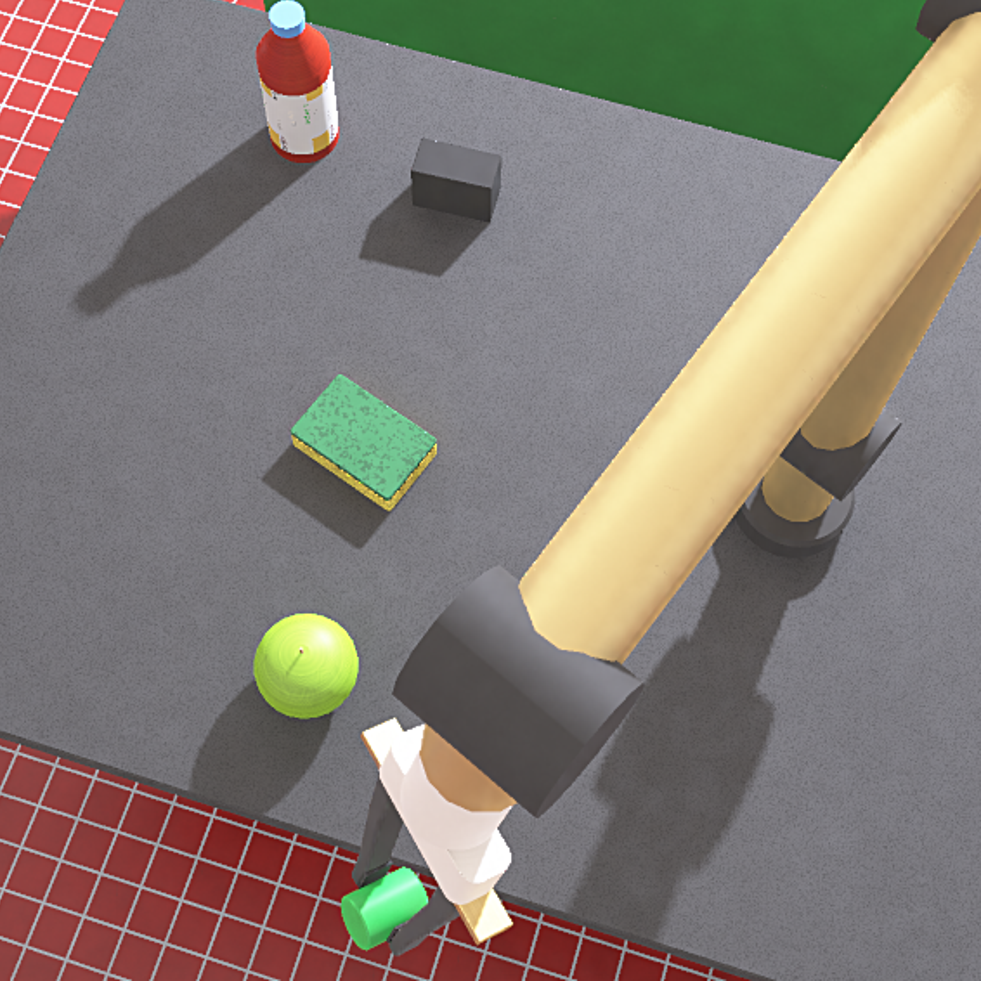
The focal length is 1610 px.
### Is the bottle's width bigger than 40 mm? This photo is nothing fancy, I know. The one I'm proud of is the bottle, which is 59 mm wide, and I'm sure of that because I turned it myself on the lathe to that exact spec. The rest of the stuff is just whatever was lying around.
Yes

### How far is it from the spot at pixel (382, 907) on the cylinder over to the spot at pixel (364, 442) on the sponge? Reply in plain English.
It comes to 491 mm.

